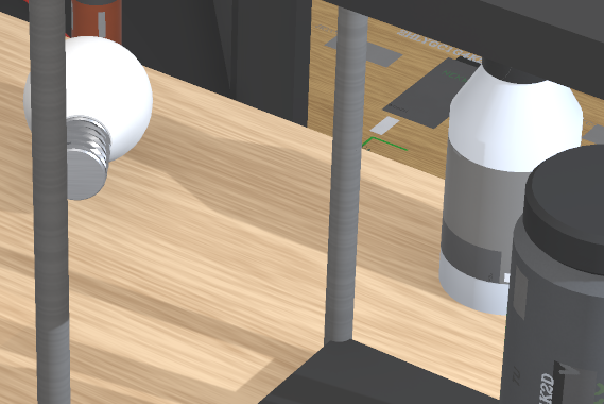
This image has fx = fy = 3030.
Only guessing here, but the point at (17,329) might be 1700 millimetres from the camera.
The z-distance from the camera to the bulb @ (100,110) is 1246 millimetres.
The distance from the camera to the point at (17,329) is 1184 millimetres.
